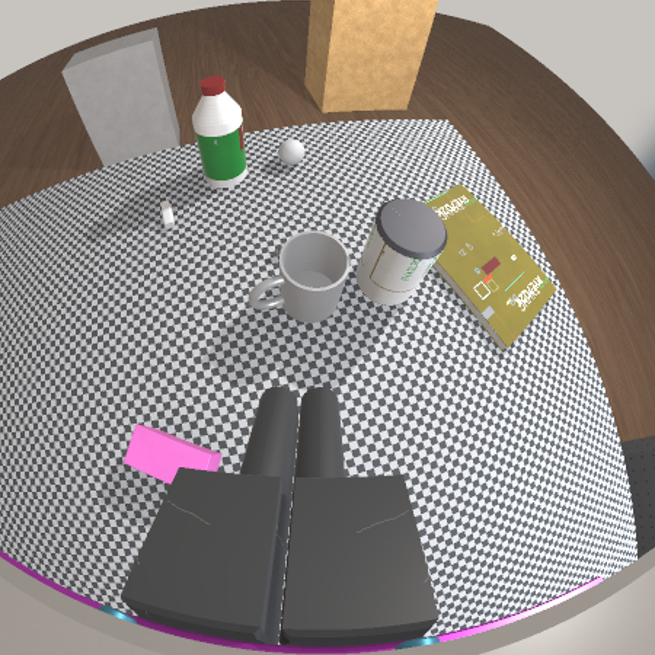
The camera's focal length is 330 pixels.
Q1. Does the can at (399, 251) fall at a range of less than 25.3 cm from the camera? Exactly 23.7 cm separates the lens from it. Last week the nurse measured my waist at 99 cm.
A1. yes

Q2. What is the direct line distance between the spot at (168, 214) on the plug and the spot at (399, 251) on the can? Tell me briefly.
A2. Straight line: 25.2 cm.

